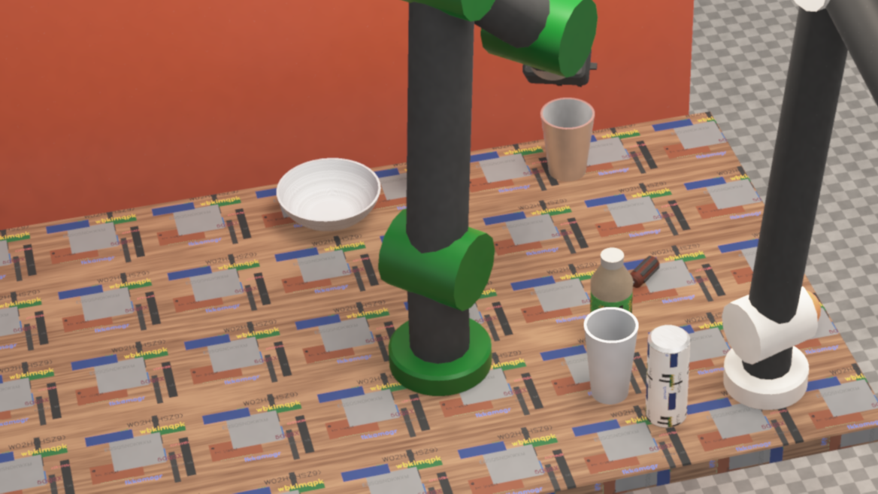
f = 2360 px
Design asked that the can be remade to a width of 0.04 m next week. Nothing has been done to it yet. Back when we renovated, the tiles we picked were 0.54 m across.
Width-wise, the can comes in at 0.05 m.
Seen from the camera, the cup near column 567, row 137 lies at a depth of 3.36 m.
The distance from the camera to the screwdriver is 3.22 m.
